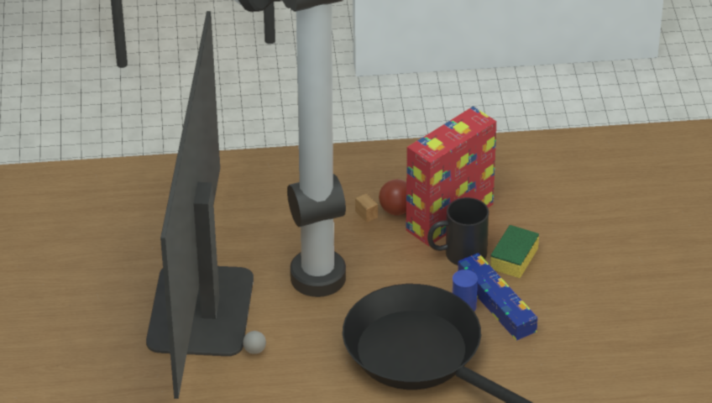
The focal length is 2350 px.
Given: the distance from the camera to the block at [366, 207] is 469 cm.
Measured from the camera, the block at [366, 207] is 469 cm away.
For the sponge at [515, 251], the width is 7 cm.
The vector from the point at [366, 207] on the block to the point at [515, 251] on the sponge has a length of 32 cm.
